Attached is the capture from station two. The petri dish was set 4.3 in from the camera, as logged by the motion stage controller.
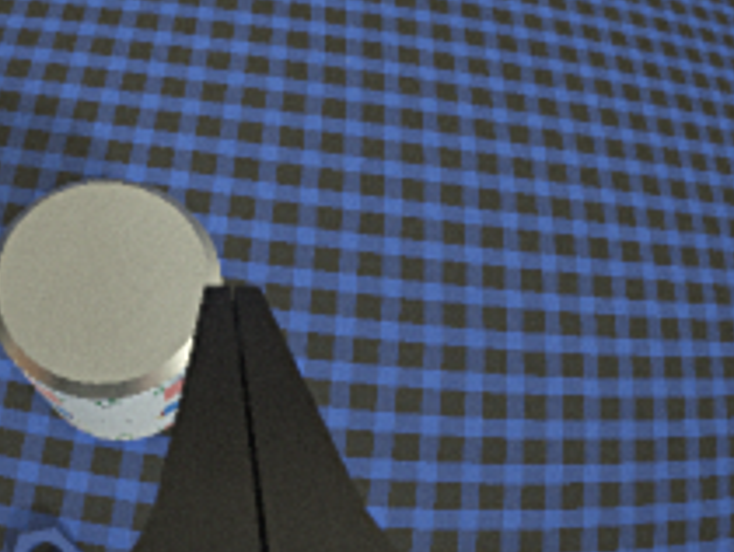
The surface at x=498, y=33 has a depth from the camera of 17 in.
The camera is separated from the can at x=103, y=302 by 8.2 in.
